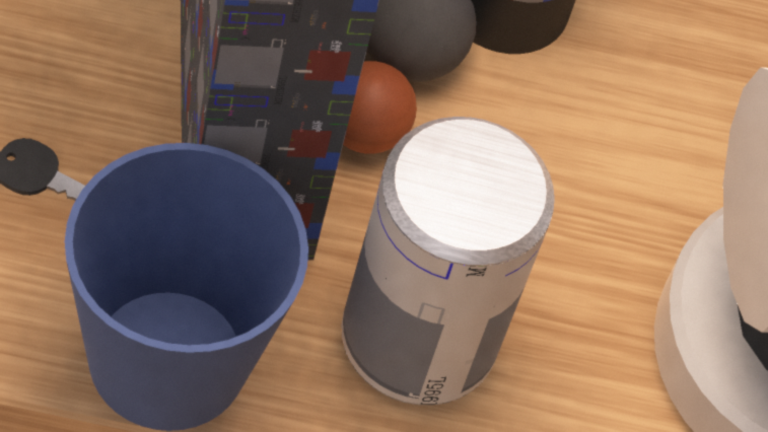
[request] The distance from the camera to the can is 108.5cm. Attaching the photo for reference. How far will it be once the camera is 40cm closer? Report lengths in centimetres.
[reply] 68.5cm.
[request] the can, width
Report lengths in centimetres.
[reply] 7.5cm.
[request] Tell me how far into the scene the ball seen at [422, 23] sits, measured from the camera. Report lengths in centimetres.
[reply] 126cm.
